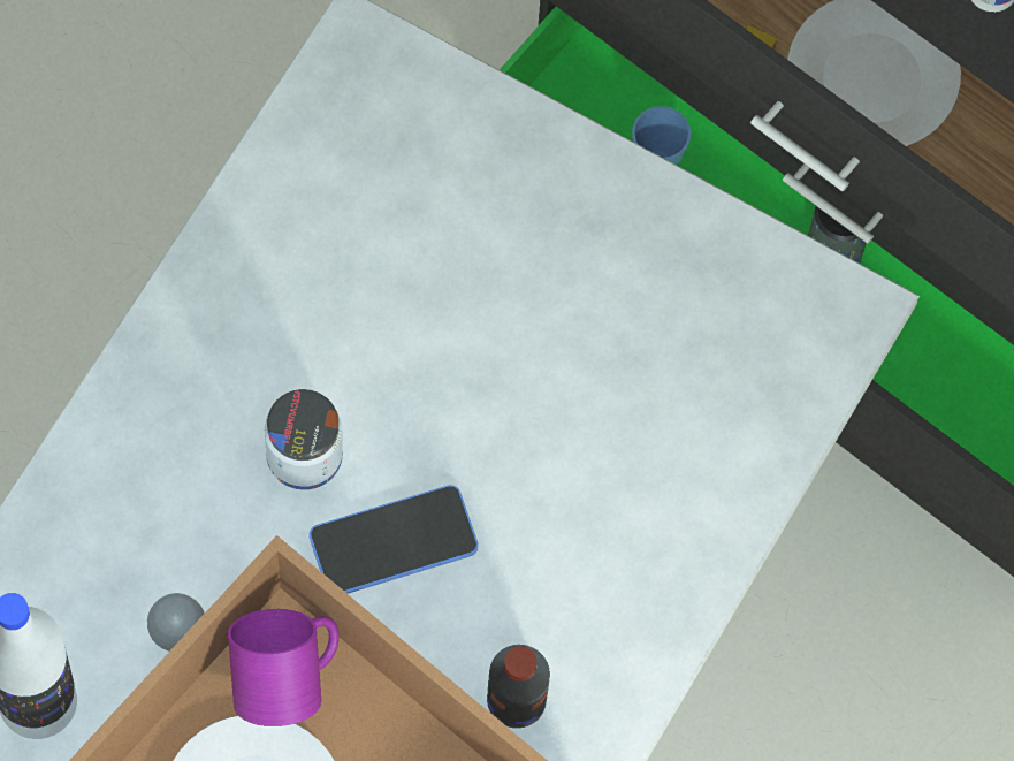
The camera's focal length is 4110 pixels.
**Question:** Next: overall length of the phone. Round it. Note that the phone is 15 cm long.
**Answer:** 15 cm

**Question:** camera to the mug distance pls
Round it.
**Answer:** 376 cm

